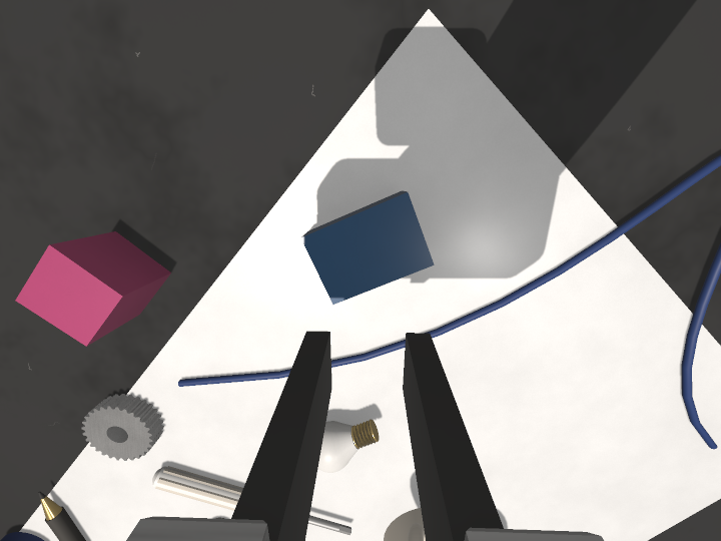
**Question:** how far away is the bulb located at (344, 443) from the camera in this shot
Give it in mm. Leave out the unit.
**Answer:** 180

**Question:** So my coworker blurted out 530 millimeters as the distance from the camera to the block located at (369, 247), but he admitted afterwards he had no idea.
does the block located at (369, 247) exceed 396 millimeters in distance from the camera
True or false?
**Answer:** false

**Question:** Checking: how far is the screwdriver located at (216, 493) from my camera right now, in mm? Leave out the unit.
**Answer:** 209

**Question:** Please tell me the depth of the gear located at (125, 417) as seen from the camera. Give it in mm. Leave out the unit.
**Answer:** 187

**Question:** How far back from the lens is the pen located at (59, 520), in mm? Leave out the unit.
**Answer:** 222

